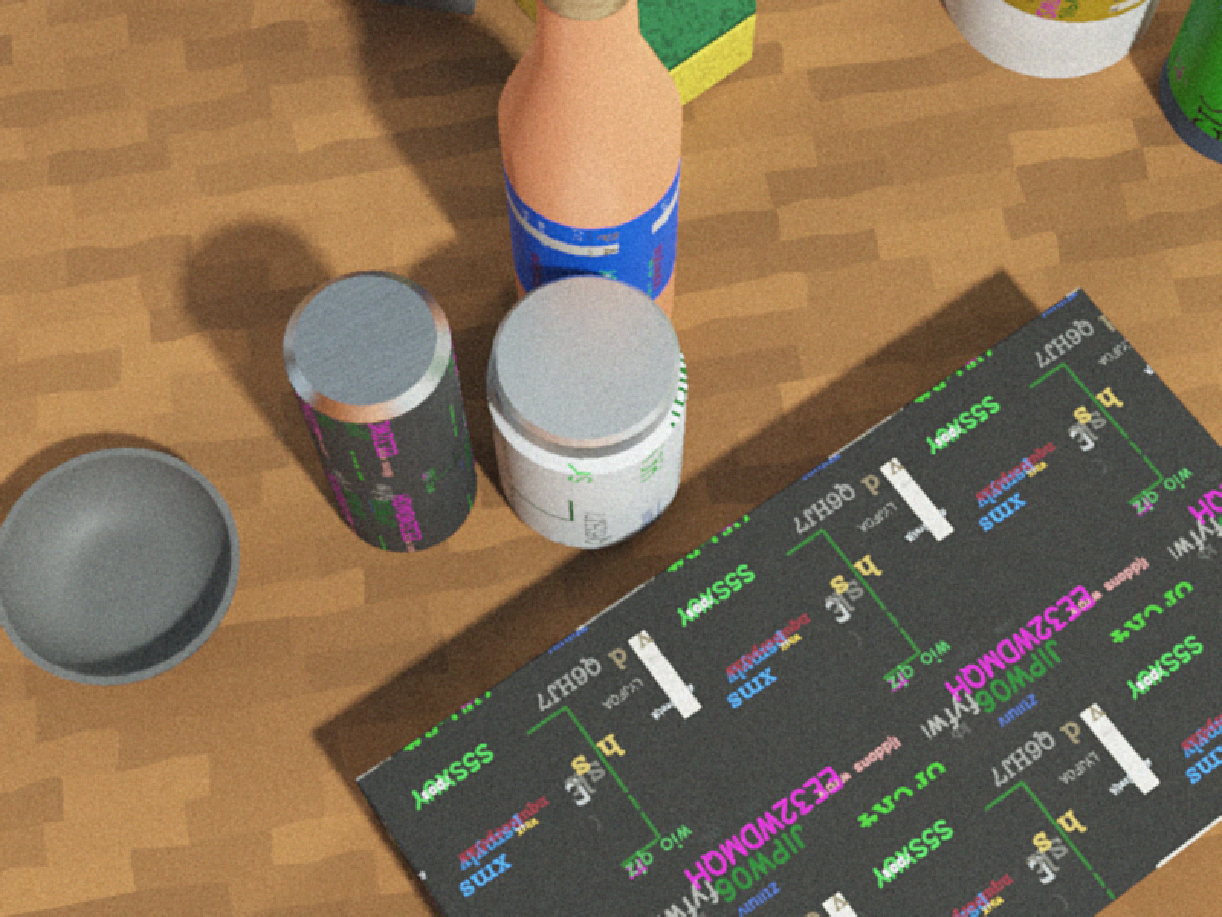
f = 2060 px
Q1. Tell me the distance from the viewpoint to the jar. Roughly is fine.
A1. 27 inches

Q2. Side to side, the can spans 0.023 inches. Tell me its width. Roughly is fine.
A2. Roughly 2 inches. The 0.023 inches figure must have the wrong number or unit.

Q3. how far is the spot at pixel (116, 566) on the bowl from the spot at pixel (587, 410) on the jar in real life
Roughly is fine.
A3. 8 inches

